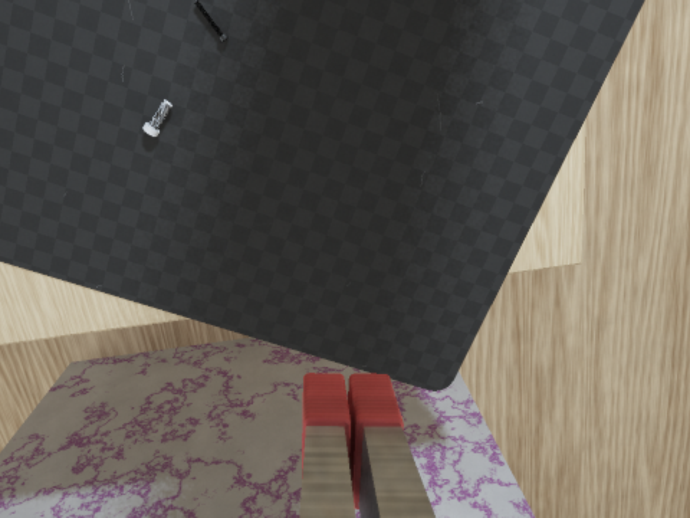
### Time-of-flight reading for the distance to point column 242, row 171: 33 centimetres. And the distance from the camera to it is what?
The depth of point column 242, row 171 is 33 centimetres.

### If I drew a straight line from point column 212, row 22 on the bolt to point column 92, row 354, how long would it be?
Measured in 3D, the distance from point column 212, row 22 on the bolt to point column 92, row 354 is 91 centimetres.

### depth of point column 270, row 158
The depth of point column 270, row 158 is 32.9 centimetres.

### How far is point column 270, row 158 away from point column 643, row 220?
Measured in 3D, the distance from point column 270, row 158 to point column 643, row 220 is 91.6 centimetres.

